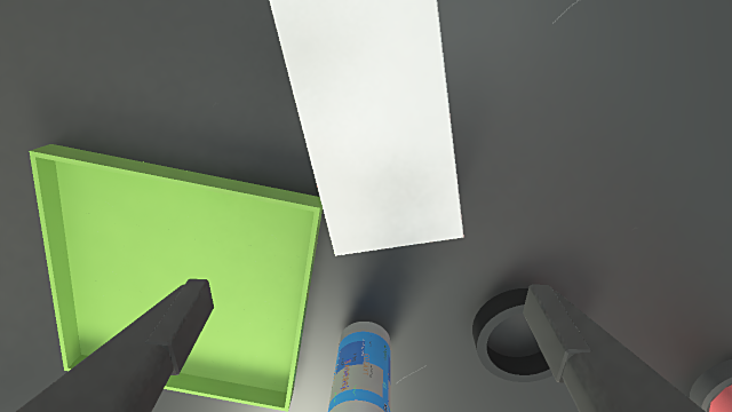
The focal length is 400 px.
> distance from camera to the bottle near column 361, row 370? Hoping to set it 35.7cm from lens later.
34.3cm
